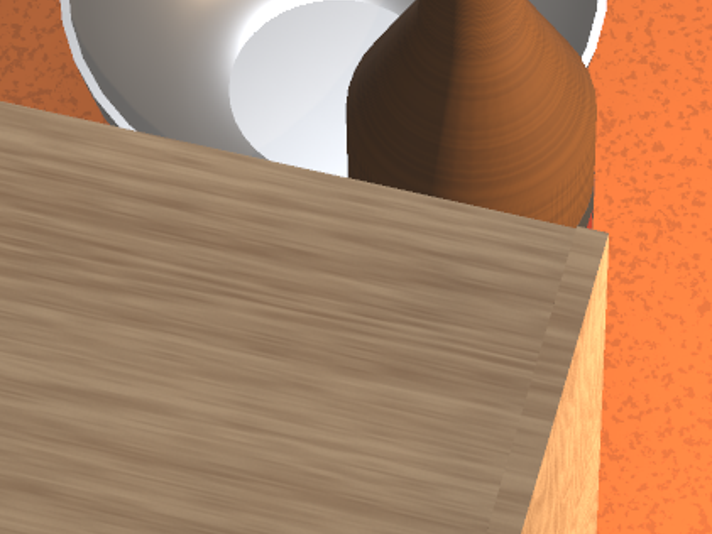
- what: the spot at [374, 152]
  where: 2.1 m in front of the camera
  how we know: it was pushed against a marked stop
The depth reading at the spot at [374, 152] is 2.1 m.
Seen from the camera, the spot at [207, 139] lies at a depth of 2.4 m.
